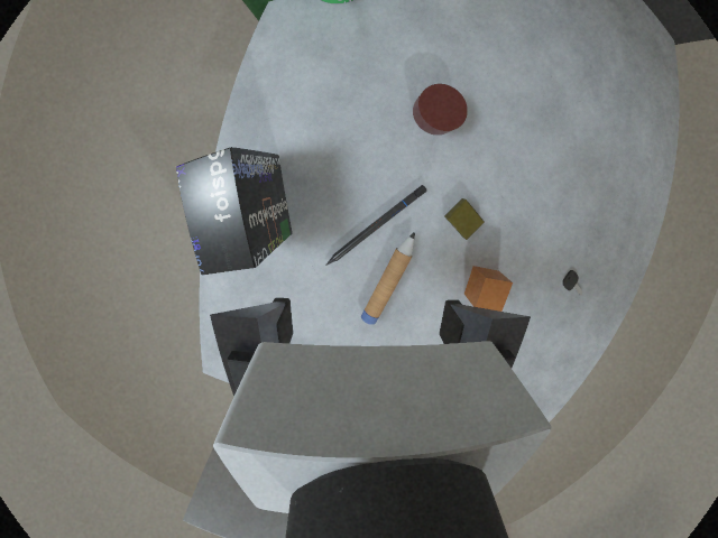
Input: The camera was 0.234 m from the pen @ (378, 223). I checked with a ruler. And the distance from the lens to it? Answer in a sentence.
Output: The camera depth at the pen @ (378, 223) is 0.234 m.
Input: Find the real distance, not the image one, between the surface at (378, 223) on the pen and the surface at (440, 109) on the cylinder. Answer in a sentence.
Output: The distance from the surface at (378, 223) on the pen to the surface at (440, 109) on the cylinder is 0.114 m.
